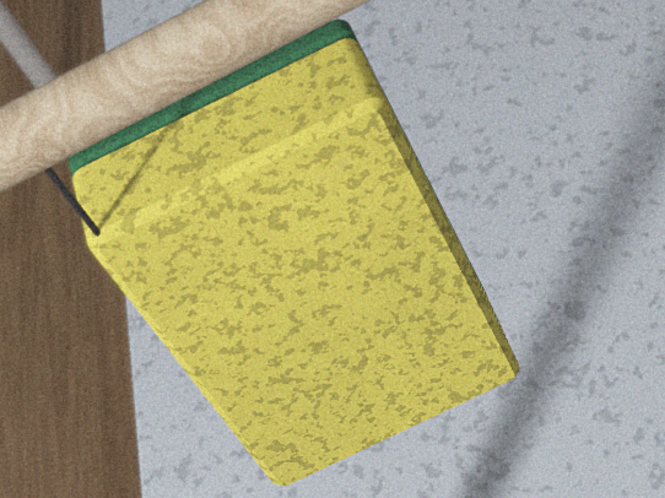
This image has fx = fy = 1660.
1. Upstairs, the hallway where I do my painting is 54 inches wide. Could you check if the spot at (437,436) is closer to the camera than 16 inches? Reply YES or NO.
NO
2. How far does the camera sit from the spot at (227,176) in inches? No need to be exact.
~13 inches
